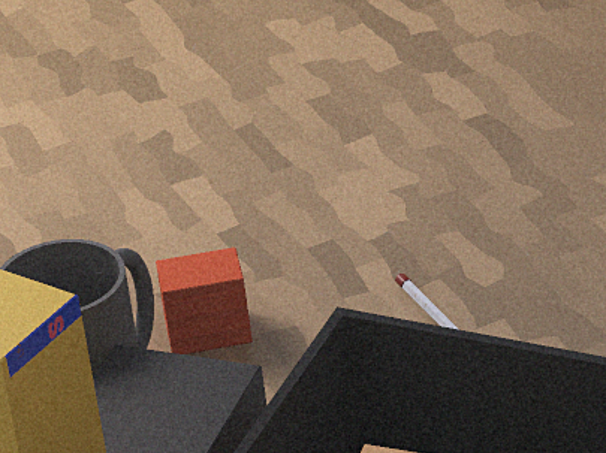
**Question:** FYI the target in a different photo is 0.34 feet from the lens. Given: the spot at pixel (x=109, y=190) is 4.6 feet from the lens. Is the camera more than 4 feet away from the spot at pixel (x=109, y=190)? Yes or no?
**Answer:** yes

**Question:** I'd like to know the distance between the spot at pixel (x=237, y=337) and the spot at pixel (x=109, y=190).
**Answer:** around 0.5 feet

